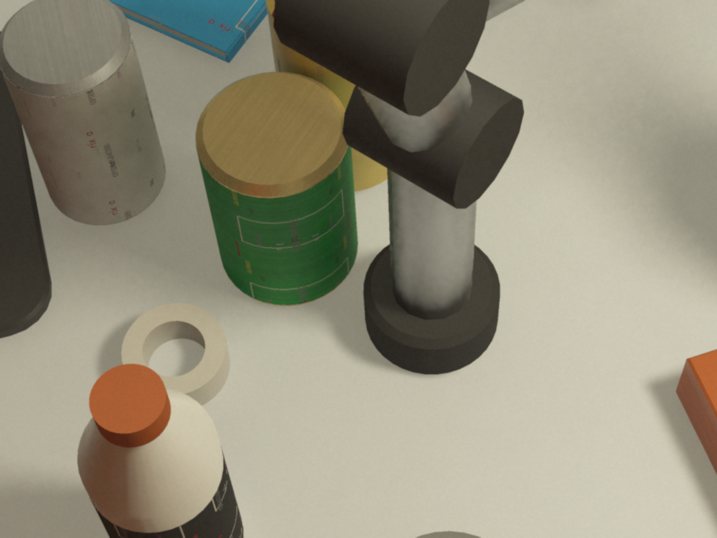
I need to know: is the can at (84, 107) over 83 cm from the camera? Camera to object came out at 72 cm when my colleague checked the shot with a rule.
No
